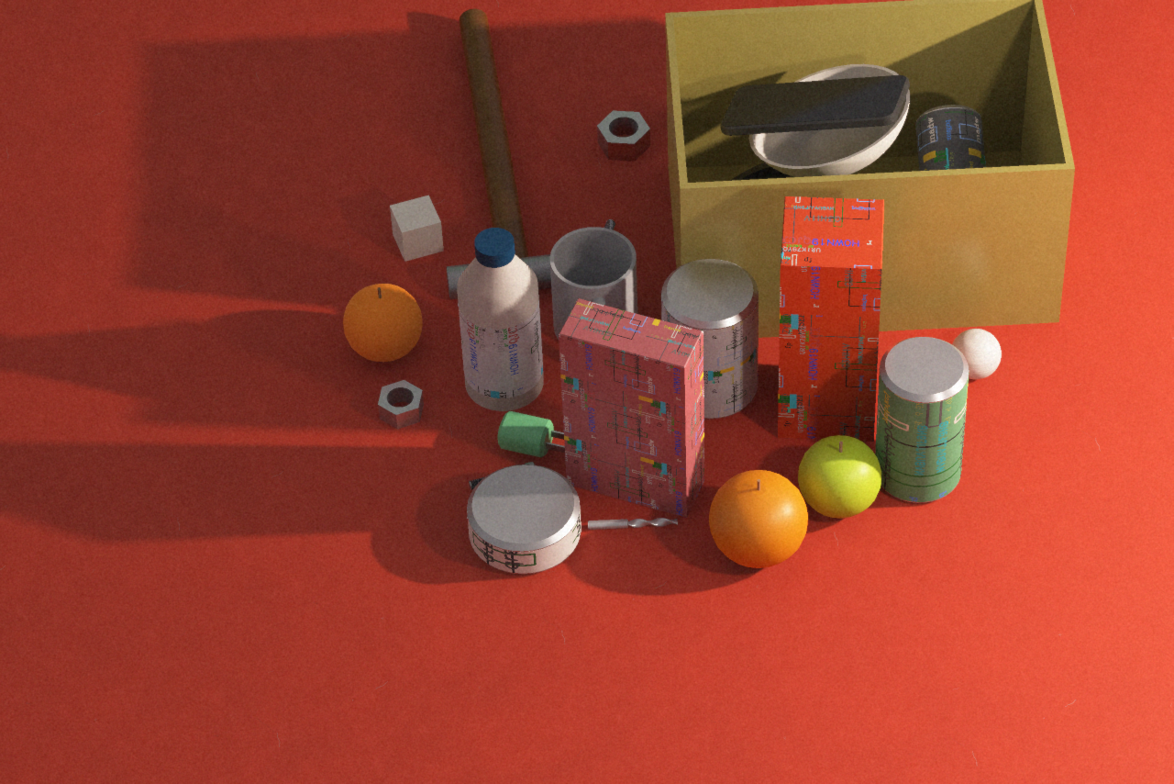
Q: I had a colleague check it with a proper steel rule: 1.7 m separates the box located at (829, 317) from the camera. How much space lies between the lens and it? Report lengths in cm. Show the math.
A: Depth = 170.0 cm (your figure)
No estimate is needed, so the answer is 170.0 cm.
